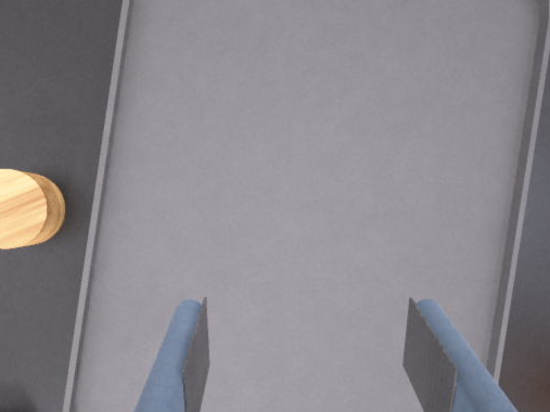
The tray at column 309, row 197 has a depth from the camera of 23 cm.
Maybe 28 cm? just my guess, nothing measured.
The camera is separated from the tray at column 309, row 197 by 23 cm.
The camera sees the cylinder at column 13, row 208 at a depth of 20 cm.
